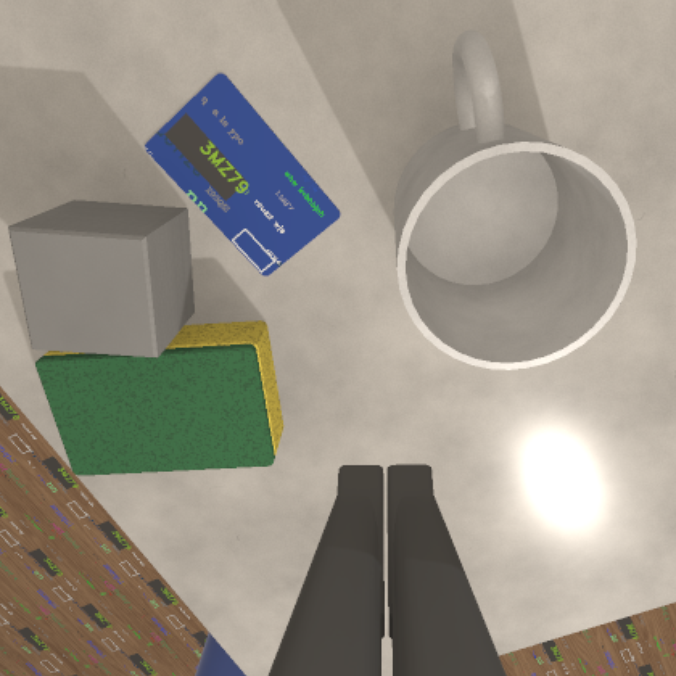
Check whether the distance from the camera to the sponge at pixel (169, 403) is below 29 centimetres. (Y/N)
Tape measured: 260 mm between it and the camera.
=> Y.
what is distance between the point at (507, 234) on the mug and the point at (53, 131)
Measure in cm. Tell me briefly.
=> Straight line: 19.8 centimetres.
